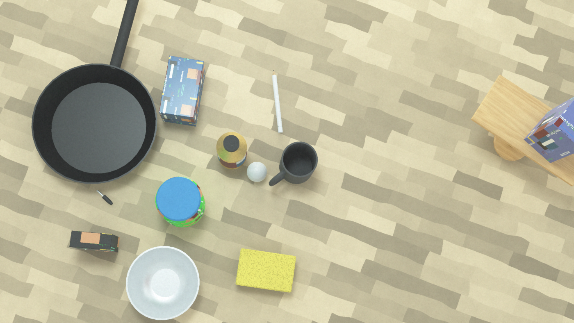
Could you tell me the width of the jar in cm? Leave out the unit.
10

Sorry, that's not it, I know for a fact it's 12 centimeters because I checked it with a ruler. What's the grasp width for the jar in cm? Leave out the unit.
12

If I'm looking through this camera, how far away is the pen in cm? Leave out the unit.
175

